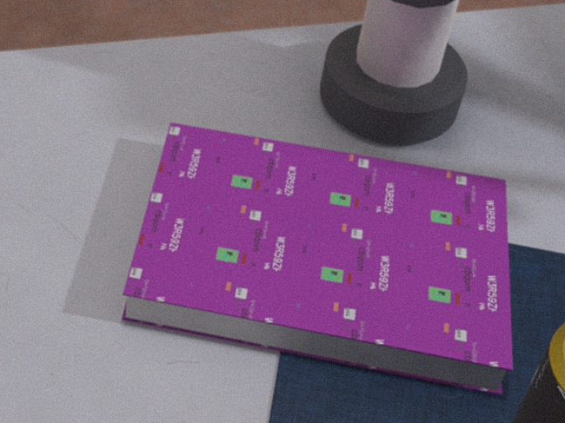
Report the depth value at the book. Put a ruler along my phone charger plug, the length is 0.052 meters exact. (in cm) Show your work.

Actual span ≈ 19.9 cm
Opposite edges: (144, 216), (510, 288)
Span in pixels = √((510 - 144)² + (288 - 216)²) = 373 px
Focal length ≈ 1150 px
Distance from the camera = focal length × actual span / span in pixels = 1150 × 19.9 / 373 = 61.4 cm
